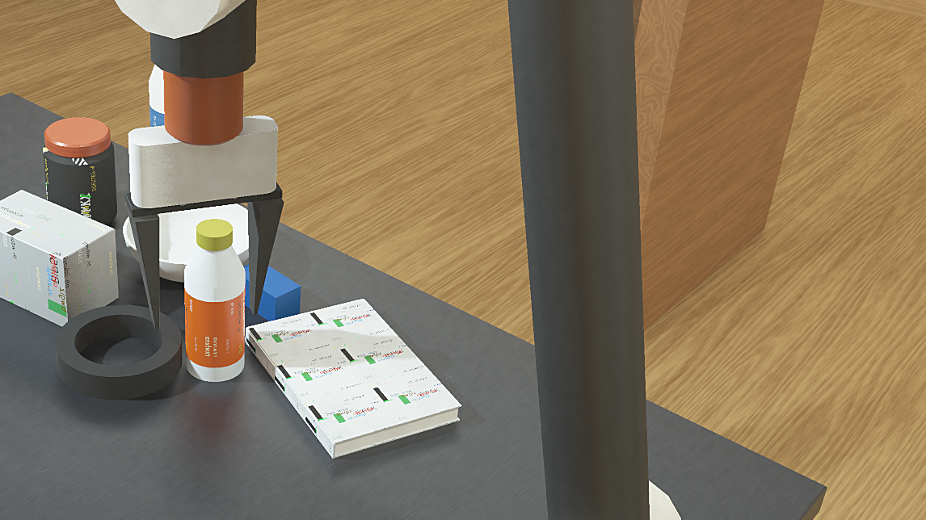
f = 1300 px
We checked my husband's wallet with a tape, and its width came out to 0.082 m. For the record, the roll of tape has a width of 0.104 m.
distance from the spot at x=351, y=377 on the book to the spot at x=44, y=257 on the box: 0.29 m
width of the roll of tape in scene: 0.104 m
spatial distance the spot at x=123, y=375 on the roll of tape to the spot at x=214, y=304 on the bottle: 0.096 m
